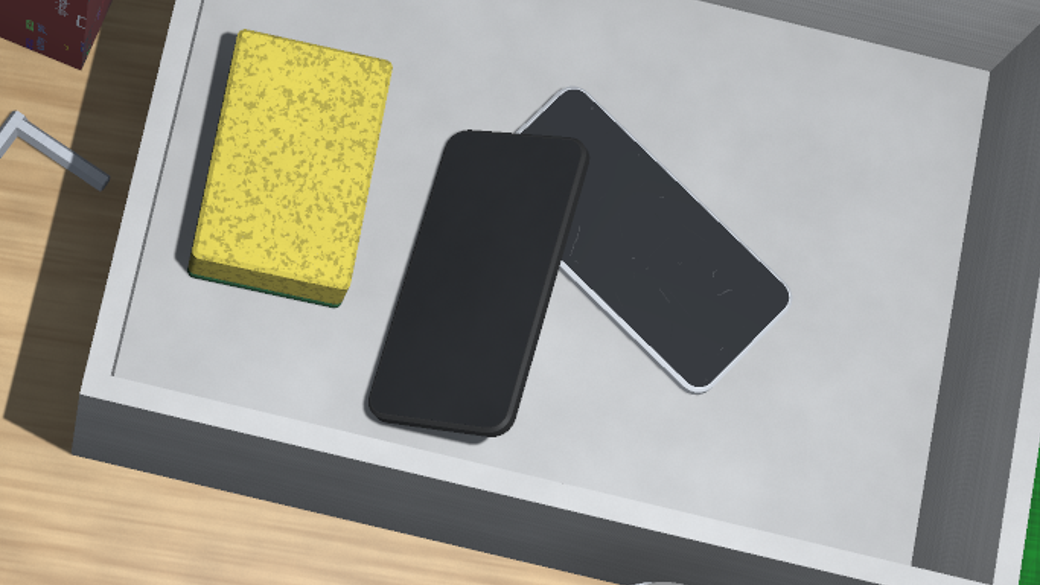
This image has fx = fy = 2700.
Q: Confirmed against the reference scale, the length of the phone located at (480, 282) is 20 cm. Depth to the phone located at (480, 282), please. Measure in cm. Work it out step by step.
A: Actual size = 20.0 cm (from the question)
Endpoints: (436, 429), (520, 134)
Size in the image = √((520 - 436)² + (429 - 134)²) = 307 px
Depth = focal length · actual size / size in the image = 2700 · 20.0 / 307 = 175.9 cm
